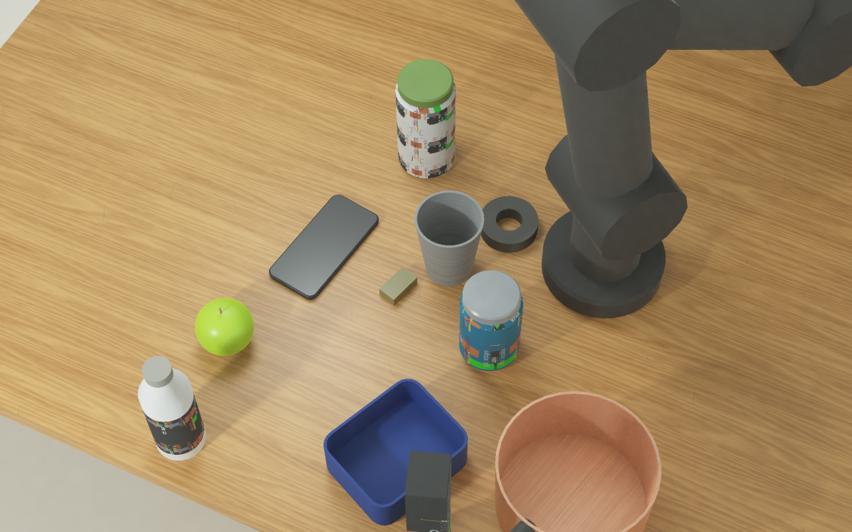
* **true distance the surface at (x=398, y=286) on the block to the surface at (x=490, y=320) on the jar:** 0.18 m.
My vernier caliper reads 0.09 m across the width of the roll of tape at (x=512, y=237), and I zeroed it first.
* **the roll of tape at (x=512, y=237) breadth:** 0.09 m.
